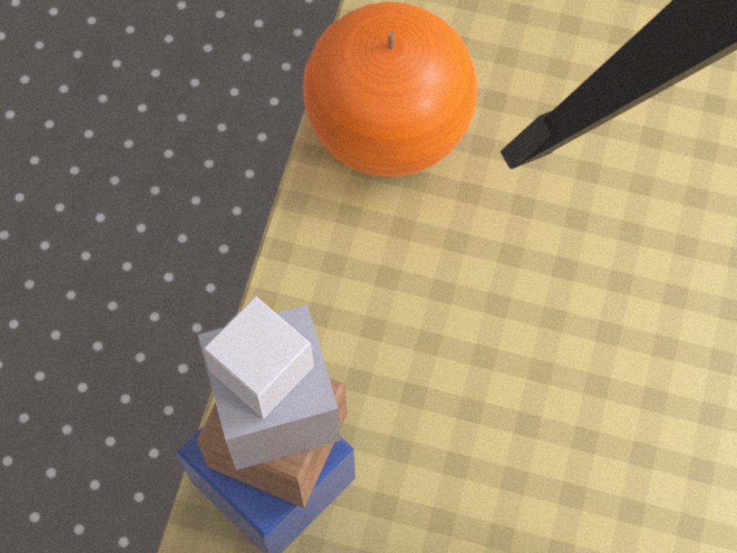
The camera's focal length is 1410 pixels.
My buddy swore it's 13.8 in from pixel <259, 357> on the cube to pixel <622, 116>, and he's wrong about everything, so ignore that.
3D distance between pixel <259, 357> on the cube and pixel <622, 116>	10.8 in
